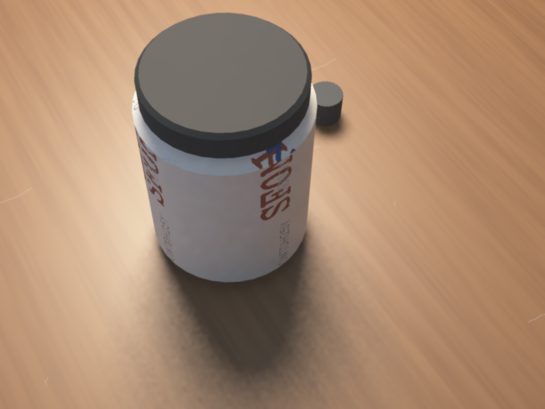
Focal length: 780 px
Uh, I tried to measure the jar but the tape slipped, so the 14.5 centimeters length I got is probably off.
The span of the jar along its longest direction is 12.6 centimeters.
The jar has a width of 7.5 centimeters.
